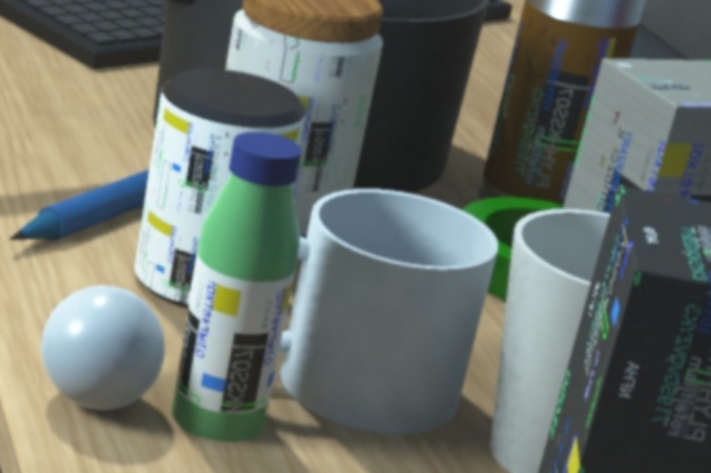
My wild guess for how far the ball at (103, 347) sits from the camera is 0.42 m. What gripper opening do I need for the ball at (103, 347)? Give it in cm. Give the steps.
Depth ≈ 82.8 cm
Endpoints: (42, 347), (165, 347)
Size in pixels = 165 − 42 = 123 px
Focal length ≈ 1840 px
Physical size = depth × size in pixels / focal length = 82.8 × 123 / 1840 = 5.5 cm
